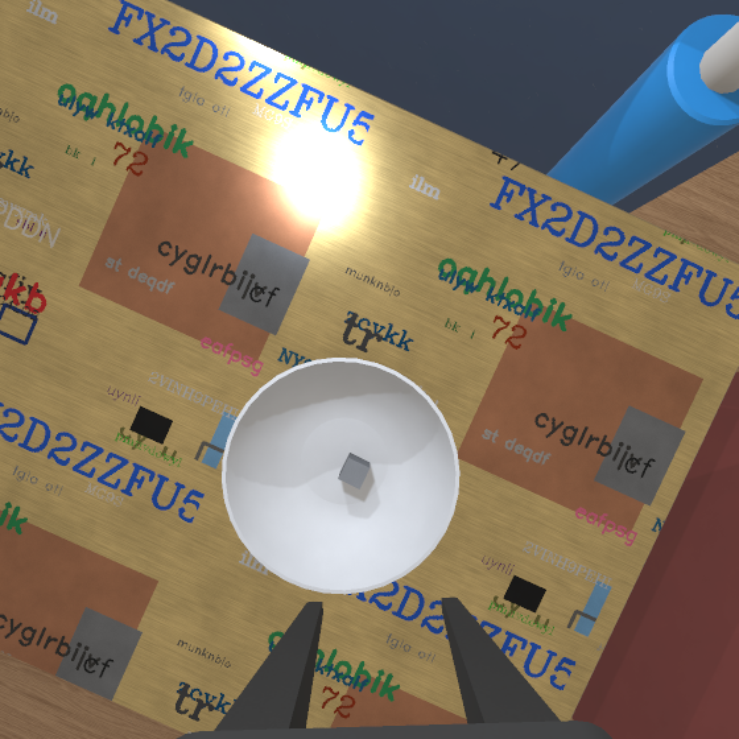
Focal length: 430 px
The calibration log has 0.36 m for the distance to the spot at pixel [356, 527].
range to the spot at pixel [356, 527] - 0.36 m.
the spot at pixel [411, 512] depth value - 0.35 m.
